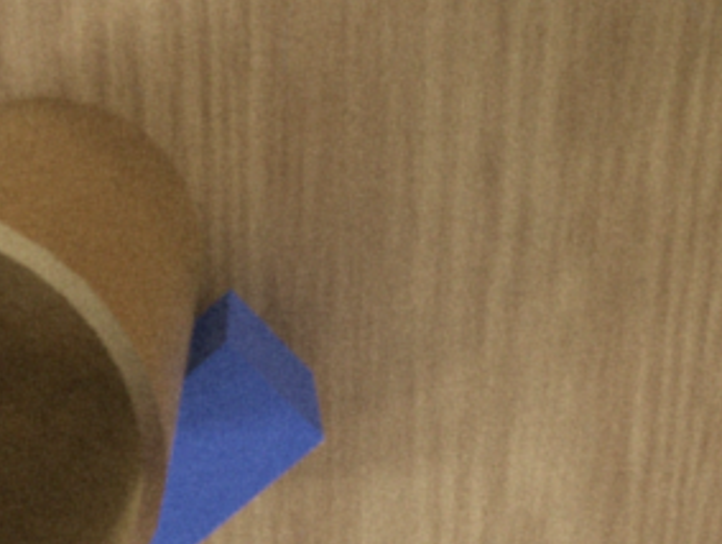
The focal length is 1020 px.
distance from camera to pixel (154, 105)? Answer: around 22.2 cm
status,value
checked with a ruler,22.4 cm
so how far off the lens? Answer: 22.4 cm
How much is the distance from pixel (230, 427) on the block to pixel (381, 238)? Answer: around 6 cm
